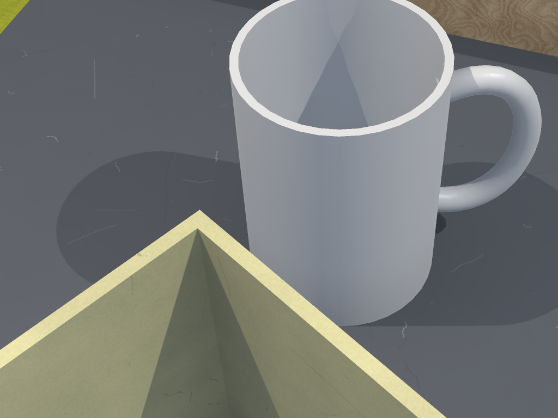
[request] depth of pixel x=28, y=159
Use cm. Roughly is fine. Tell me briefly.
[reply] Pixel x=28, y=159 has a depth from the camera of 45cm.
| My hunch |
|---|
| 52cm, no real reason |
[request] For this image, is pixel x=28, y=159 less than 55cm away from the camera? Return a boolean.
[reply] true
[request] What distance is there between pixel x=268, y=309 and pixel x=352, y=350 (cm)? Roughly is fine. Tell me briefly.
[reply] Taking depth into account, pixel x=268, y=309 and pixel x=352, y=350 are 3cm apart.
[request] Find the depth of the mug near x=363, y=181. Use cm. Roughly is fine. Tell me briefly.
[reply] The distance between the lens and the mug near x=363, y=181 is 32cm.
